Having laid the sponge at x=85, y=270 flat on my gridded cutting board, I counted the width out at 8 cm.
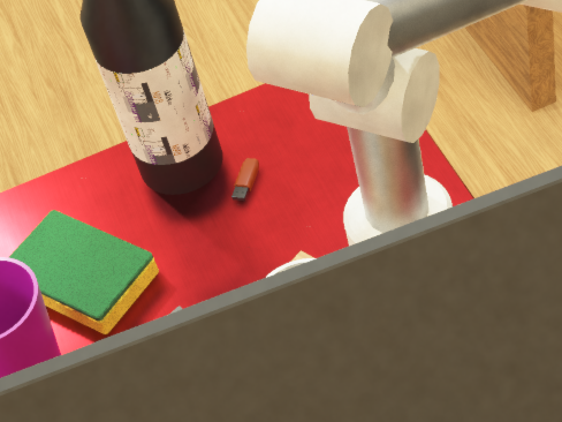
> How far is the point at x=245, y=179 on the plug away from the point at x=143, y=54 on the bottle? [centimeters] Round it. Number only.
17
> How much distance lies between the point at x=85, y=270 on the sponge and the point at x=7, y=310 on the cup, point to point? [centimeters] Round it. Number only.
8
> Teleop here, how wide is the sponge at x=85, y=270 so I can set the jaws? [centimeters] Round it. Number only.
8
